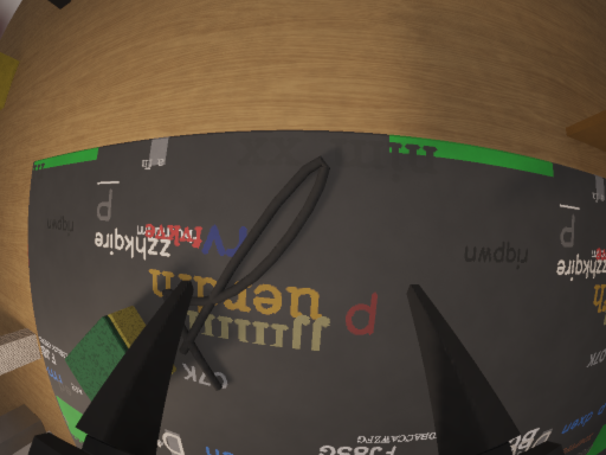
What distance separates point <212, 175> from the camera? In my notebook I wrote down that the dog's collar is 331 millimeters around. approximately 173 millimeters
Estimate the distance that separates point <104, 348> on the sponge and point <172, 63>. approximately 1076 millimeters
